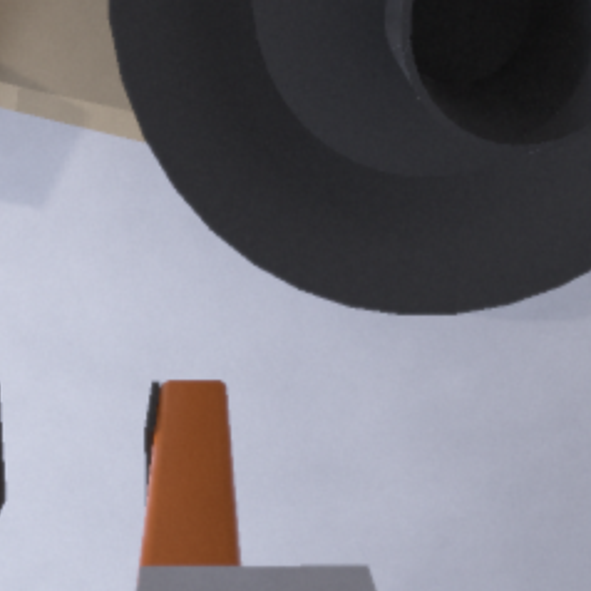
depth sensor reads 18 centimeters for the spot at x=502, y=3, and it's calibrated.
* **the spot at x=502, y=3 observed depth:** 18 centimeters.
